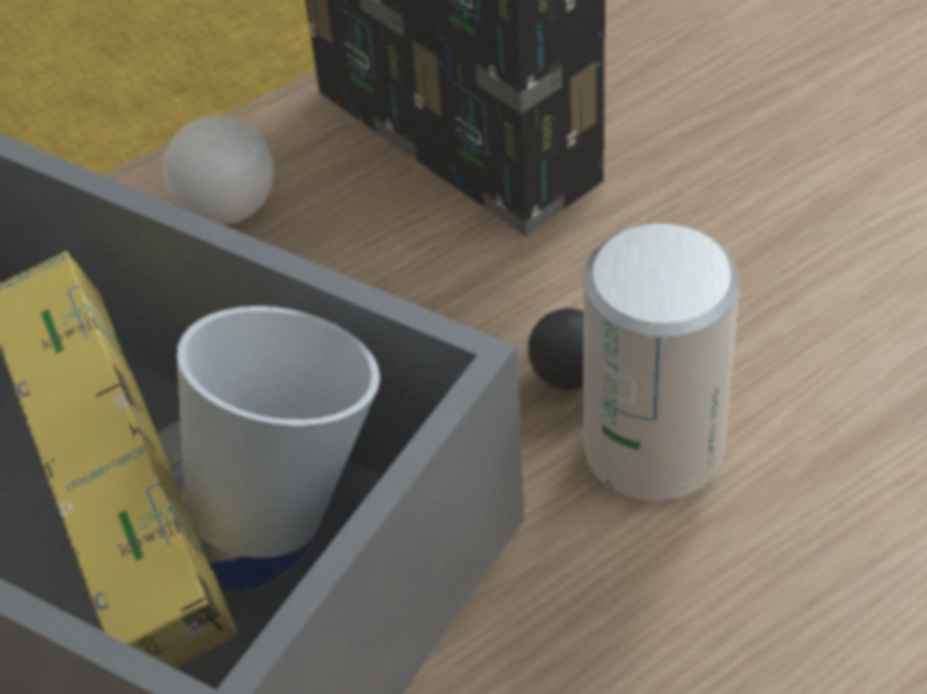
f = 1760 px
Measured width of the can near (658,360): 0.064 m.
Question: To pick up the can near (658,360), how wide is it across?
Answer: 0.064 m

